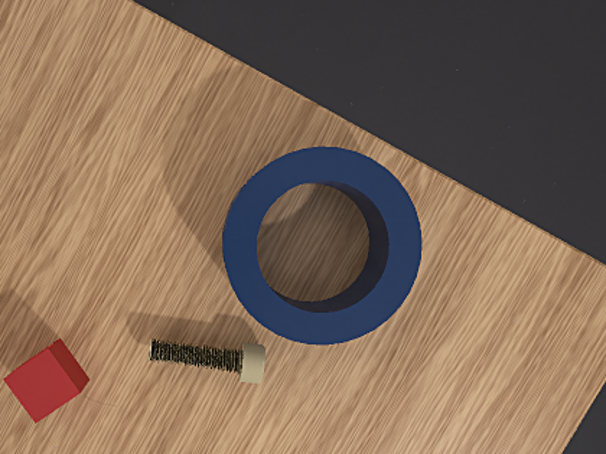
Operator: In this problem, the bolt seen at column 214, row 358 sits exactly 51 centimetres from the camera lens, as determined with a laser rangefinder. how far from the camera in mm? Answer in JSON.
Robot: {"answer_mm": 510}
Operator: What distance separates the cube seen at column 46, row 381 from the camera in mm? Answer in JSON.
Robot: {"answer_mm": 474}
